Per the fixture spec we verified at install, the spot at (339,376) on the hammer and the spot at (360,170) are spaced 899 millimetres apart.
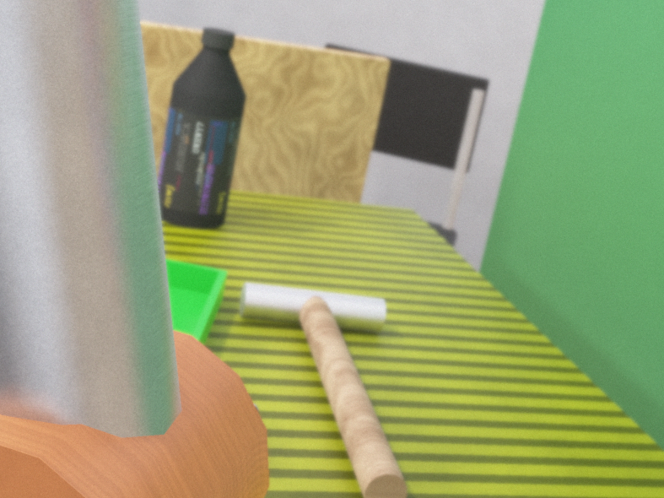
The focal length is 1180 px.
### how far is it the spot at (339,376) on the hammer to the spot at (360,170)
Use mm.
899

